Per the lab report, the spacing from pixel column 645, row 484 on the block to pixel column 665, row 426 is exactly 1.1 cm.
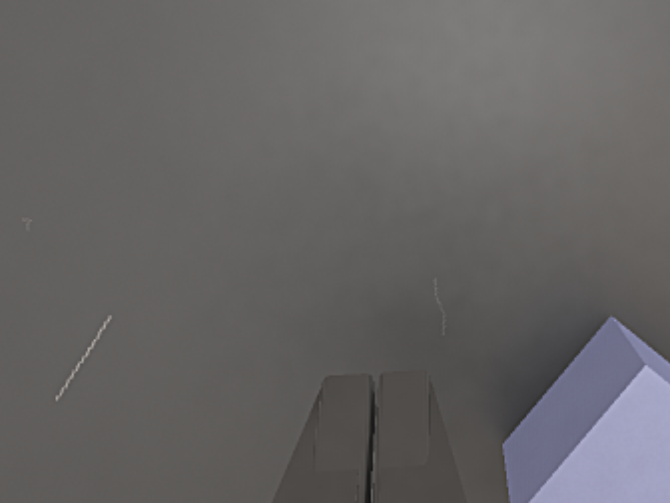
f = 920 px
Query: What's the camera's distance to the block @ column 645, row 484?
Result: about 16.5 cm
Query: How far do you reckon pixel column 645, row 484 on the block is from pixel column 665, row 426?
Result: 1.1 cm
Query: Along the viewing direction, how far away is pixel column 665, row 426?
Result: about 16.3 cm
